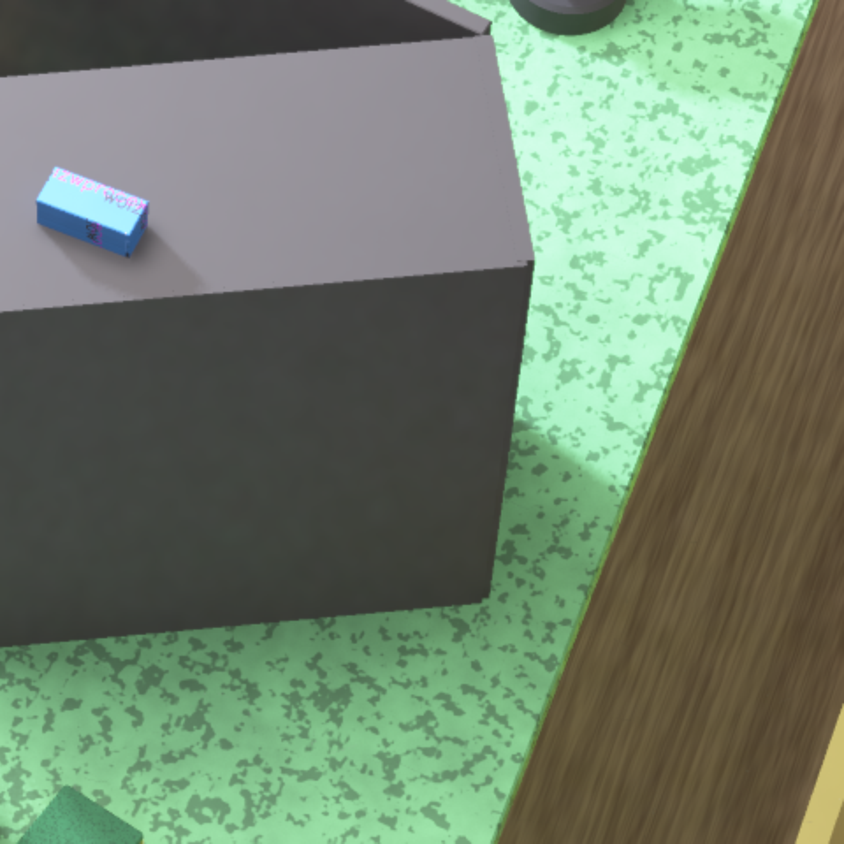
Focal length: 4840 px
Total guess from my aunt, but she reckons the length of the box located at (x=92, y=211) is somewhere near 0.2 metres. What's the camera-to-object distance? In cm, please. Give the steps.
Physical size: about 7.0 cm
Edge pixels: (41, 193), (143, 232)
Apparent size = sqrt((143 - 41)^2 + (232 - 193)^2) = 109 px
Depth = focal length * physical size / apparent size = 4840 * 7.0 / 109 = 310.8 cm
